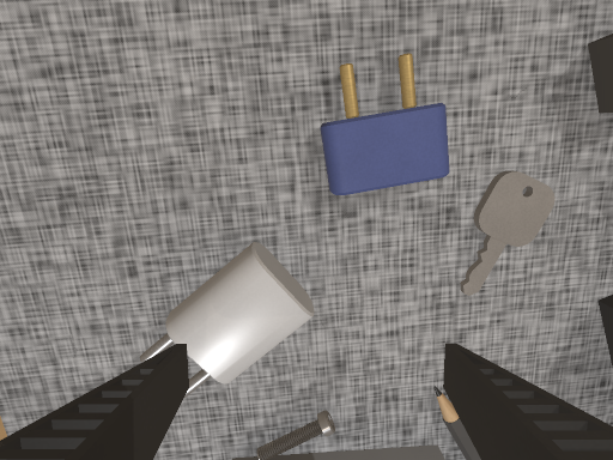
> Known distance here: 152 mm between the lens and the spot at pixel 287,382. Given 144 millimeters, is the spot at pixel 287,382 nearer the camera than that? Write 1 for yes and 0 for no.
0
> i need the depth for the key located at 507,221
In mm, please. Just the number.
137
